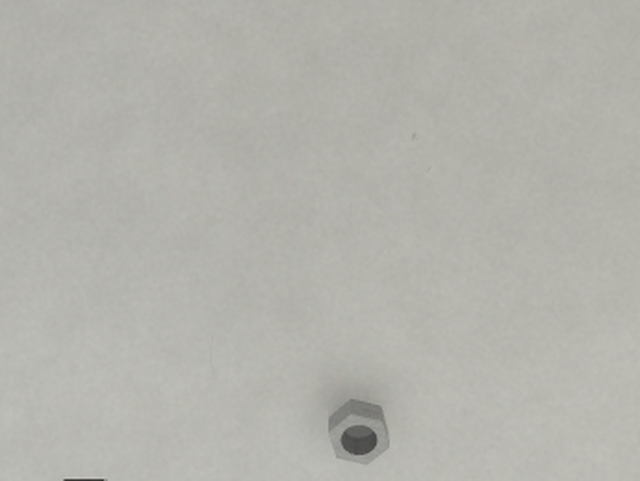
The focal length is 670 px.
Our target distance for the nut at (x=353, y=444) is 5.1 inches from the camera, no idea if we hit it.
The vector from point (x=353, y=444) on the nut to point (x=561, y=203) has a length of 2.8 inches.
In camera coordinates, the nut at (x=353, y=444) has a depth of 6.1 inches.
